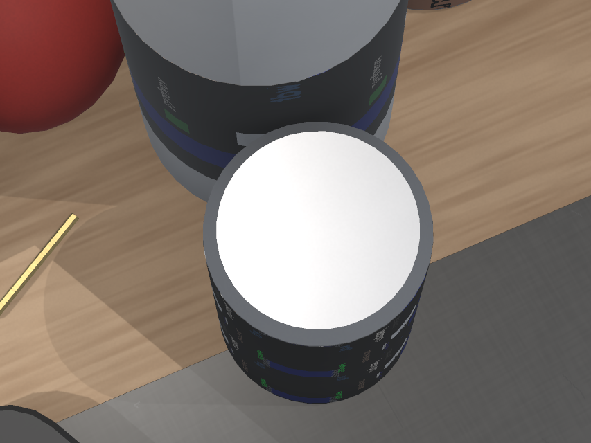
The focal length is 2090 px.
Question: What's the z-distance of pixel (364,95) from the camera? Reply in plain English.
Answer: Approximately 622 mm.

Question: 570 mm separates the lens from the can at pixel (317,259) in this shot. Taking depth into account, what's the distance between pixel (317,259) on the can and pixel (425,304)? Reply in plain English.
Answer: 124 mm

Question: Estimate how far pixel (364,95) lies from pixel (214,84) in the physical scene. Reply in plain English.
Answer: I get 62 mm.

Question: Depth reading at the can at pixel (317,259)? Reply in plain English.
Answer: It's 570 mm away.

